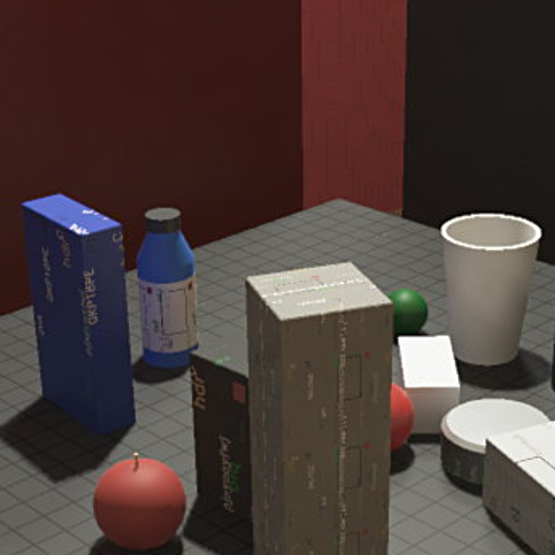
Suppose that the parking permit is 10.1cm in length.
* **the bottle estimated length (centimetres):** 14.1
